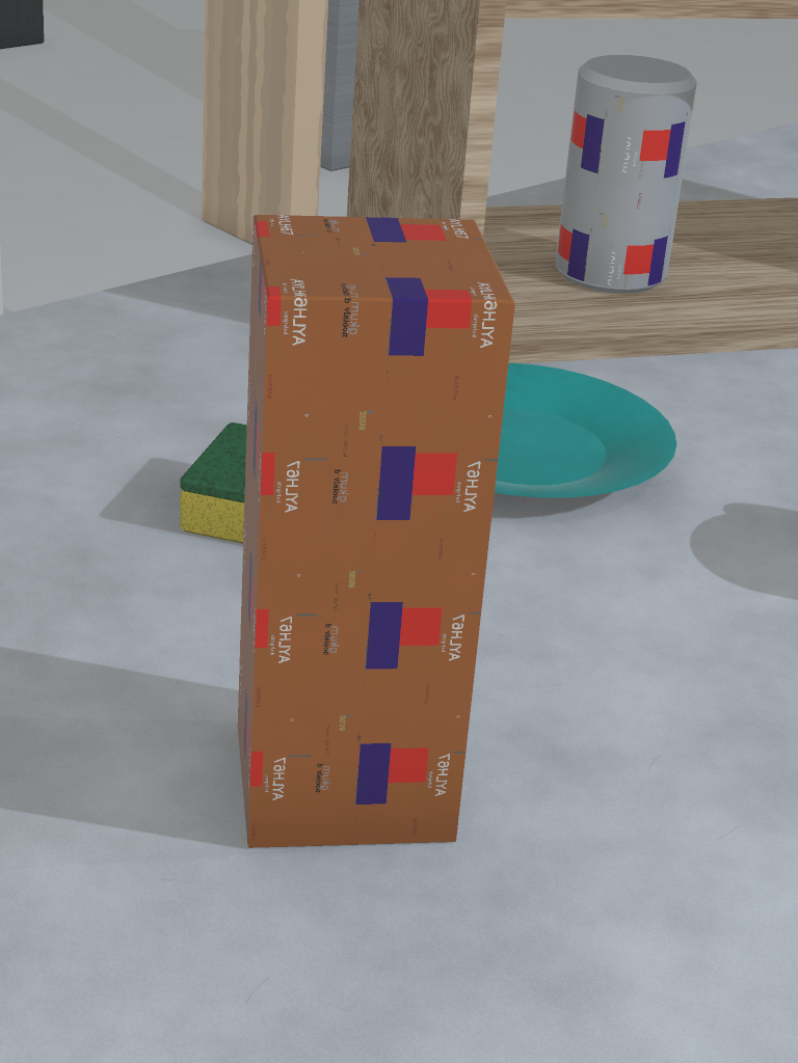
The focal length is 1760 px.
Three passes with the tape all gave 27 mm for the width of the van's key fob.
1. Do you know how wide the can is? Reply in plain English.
Just about 65 mm.
